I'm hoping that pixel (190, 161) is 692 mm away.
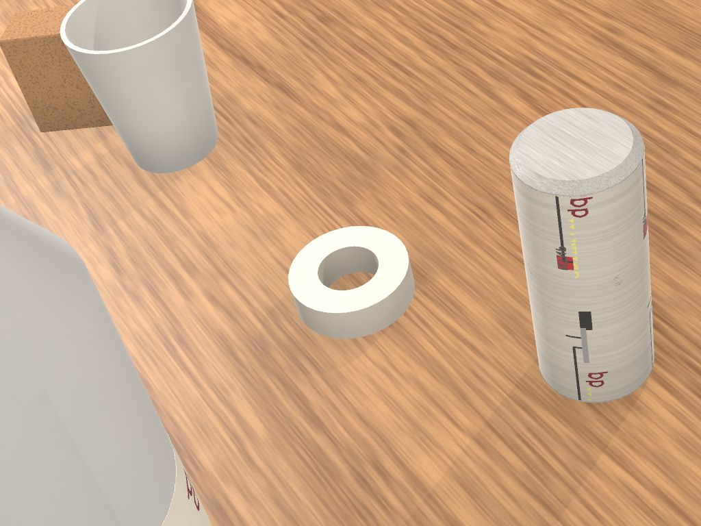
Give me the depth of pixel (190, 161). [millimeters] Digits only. 749
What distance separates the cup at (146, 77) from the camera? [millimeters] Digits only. 693
